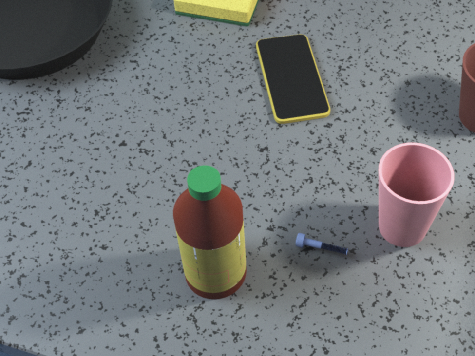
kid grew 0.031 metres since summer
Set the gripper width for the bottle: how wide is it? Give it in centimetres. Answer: The true width of the bottle is 6.4 cm.
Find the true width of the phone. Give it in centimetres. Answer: The phone has a width of 7.2 cm.
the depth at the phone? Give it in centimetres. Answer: The depth of the phone is 96.8 cm.
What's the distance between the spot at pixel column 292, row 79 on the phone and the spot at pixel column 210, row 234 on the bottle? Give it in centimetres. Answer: The straight-line distance between the spot at pixel column 292, row 79 on the phone and the spot at pixel column 210, row 234 on the bottle is 33.7 cm.
